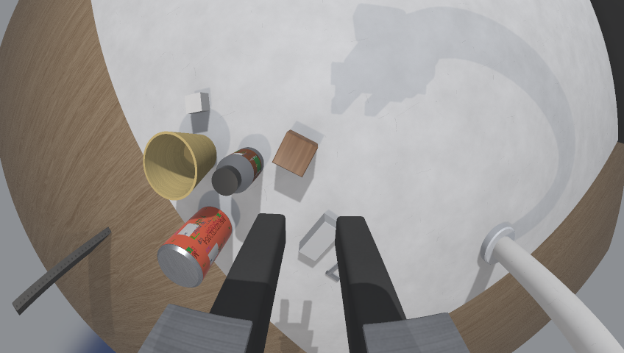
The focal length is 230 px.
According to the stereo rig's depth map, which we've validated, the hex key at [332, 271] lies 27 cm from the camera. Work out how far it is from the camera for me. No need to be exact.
27 cm
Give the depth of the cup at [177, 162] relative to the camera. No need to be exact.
22 cm
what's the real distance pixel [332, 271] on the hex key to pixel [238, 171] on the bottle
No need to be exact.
18 cm
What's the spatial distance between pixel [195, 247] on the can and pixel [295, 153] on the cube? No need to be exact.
13 cm
